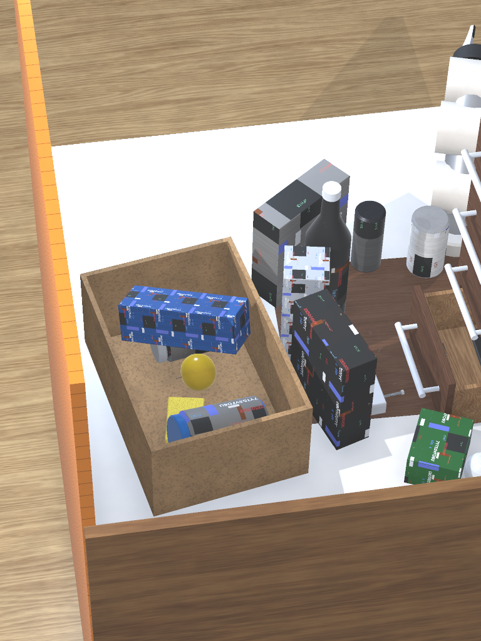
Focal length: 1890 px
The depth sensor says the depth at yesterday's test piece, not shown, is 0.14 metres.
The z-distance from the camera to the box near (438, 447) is 2.99 metres.
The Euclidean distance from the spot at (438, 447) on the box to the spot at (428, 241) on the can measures 0.41 metres.
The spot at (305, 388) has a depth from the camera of 3.09 metres.
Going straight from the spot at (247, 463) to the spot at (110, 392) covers 0.27 metres.
